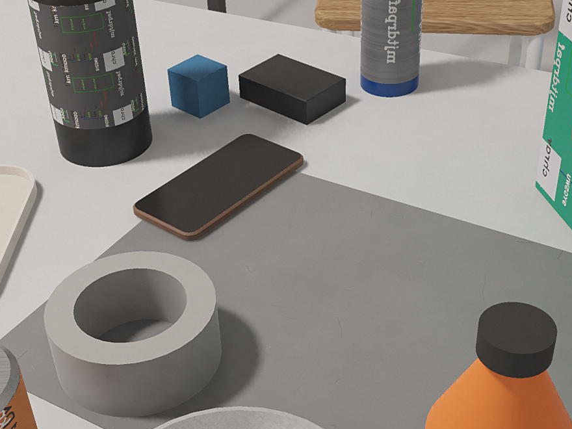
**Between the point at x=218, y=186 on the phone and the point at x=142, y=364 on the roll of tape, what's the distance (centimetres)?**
25.7

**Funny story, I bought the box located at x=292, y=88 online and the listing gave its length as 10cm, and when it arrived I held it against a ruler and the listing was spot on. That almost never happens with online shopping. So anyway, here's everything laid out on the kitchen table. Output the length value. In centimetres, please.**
10

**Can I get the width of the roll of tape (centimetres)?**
10.9

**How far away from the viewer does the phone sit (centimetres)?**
80.7

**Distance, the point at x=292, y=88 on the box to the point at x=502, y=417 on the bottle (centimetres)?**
58.2

